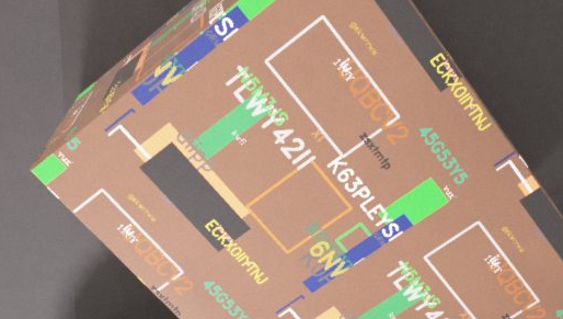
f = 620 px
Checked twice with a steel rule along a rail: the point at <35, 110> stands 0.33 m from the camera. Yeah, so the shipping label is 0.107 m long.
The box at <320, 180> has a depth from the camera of 0.251 m.
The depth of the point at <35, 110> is 0.33 m.
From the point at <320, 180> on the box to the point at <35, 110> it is 0.175 m.
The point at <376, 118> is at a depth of 0.243 m.
